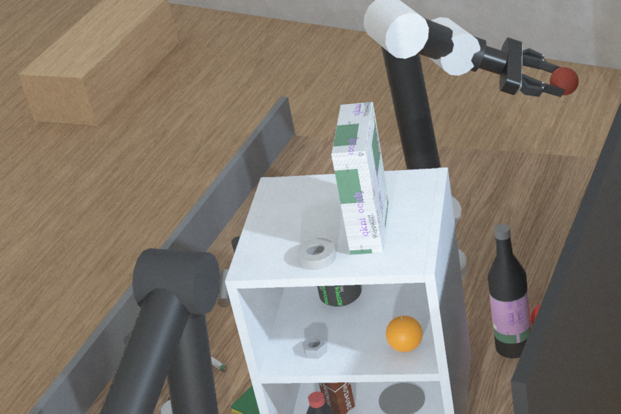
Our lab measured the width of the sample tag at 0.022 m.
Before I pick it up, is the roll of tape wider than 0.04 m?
Yes
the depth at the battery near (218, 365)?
2.6 m
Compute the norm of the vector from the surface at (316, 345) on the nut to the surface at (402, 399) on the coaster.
0.27 m
